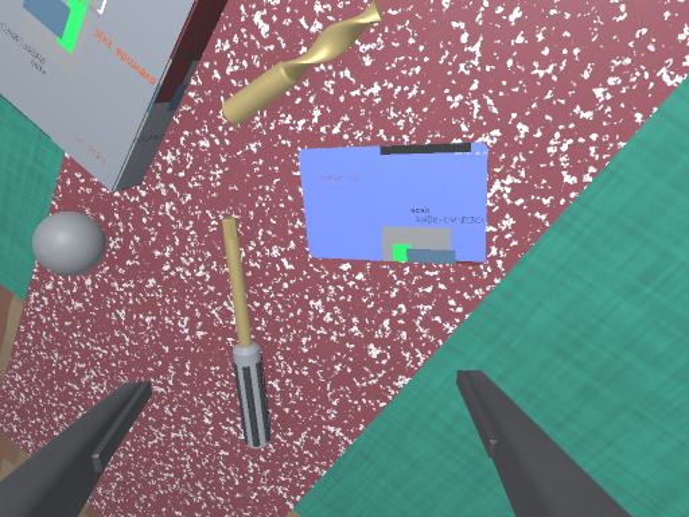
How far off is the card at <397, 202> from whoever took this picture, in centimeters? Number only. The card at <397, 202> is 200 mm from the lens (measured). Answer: 20
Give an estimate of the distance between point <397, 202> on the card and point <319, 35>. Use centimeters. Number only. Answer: 7
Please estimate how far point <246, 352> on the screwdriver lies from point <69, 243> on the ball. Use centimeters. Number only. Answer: 10.1
